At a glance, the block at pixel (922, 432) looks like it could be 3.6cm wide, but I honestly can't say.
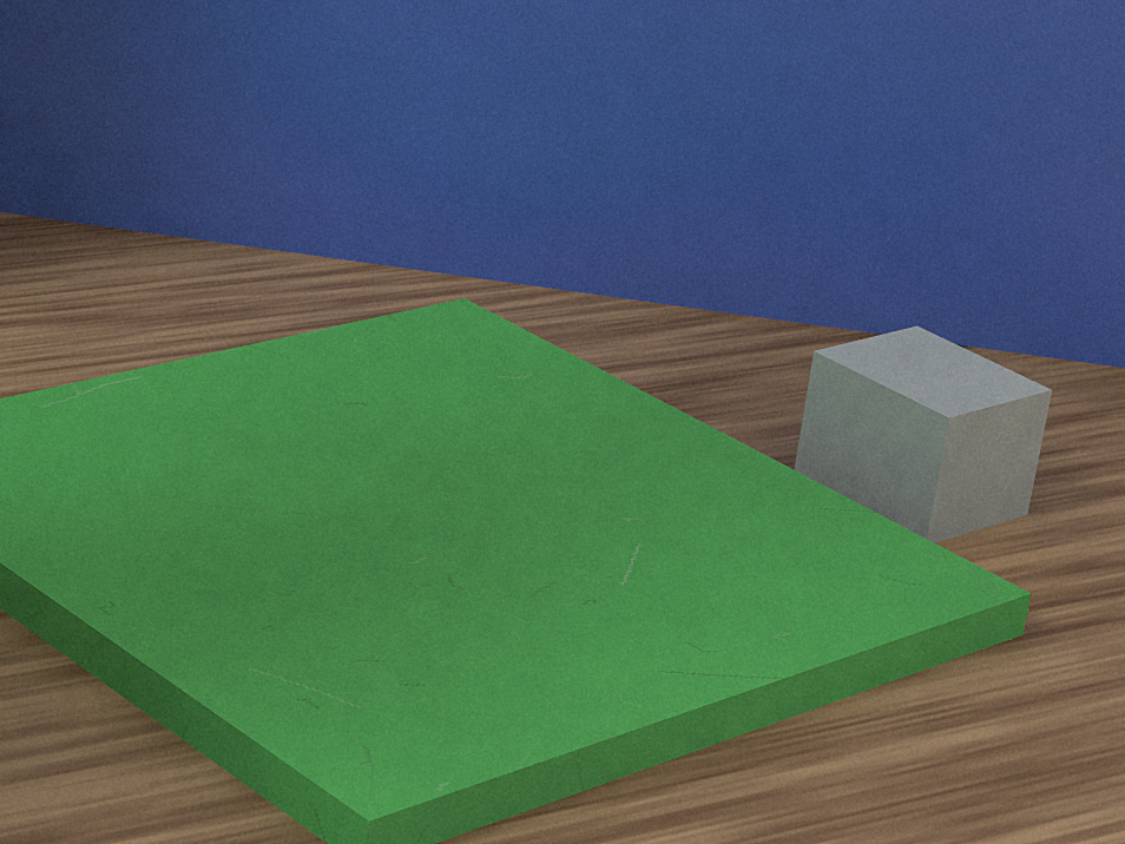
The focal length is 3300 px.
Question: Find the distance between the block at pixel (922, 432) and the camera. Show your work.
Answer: Actual size ≈ 3.2 cm
Endpoints: (809, 379), (1032, 485)
Apparent size = sqrt((1032 - 809)^2 + (485 - 379)^2) = 247 px
Depth = focal length * actual size / apparent size = 3300 * 3.2 / 247 = 42.8 cm
